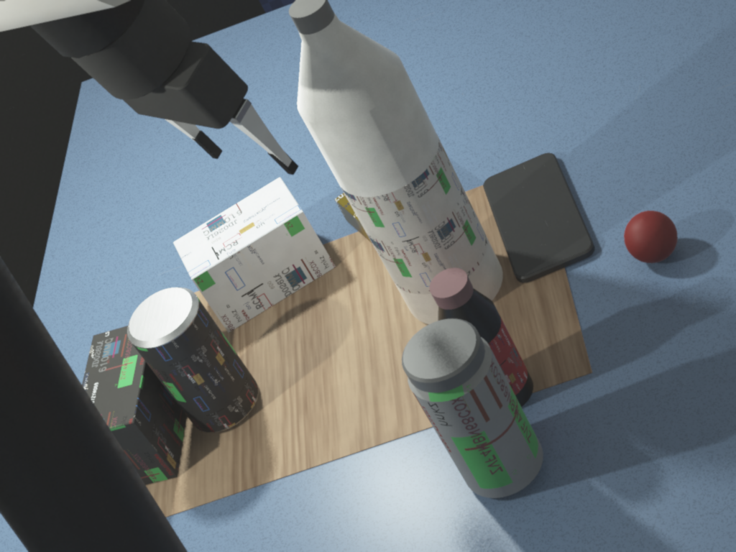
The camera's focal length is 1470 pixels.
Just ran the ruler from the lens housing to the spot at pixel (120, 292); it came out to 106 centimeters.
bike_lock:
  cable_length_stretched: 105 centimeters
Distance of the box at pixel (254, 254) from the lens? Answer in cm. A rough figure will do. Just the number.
95

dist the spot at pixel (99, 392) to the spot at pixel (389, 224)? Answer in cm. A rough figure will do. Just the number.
21

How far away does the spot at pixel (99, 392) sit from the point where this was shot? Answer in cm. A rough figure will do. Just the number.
90

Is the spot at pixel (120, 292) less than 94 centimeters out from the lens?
No

